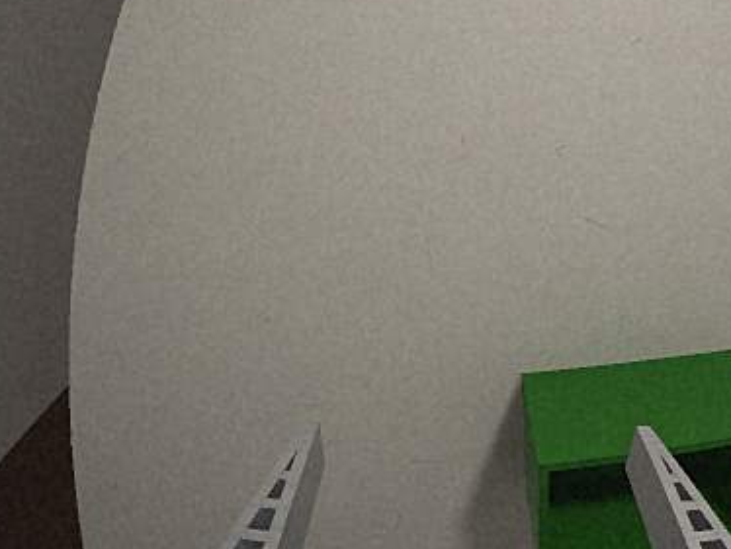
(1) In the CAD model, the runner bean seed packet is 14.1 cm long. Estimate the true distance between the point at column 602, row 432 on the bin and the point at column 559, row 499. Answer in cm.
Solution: It comes to 9 cm.
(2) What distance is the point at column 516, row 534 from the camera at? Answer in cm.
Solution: Maybe 30.3 cm.
